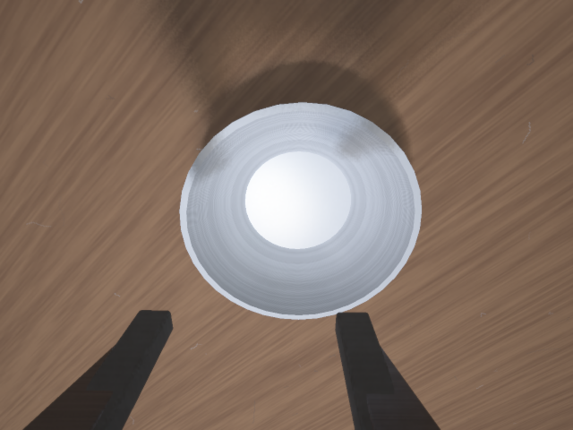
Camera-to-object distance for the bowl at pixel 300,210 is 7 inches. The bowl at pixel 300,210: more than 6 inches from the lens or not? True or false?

True.

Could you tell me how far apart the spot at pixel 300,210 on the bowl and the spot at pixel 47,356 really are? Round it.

9 inches.

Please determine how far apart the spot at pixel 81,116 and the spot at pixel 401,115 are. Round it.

7 inches.

